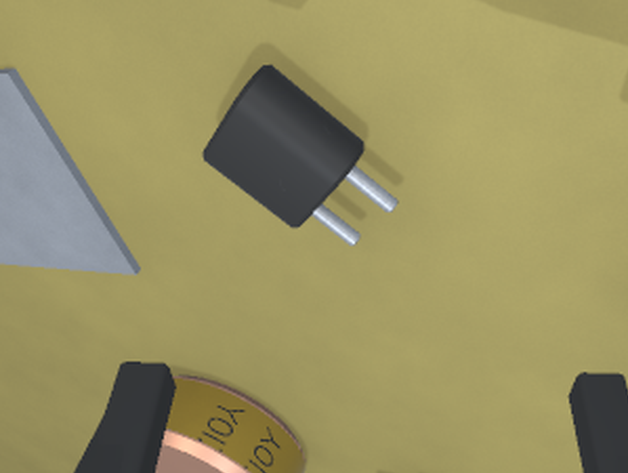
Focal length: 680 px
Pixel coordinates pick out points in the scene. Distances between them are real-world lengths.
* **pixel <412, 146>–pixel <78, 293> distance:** 18 centimeters.
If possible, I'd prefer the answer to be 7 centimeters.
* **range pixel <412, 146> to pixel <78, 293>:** 18 centimeters.
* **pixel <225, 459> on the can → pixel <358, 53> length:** 18 centimeters.
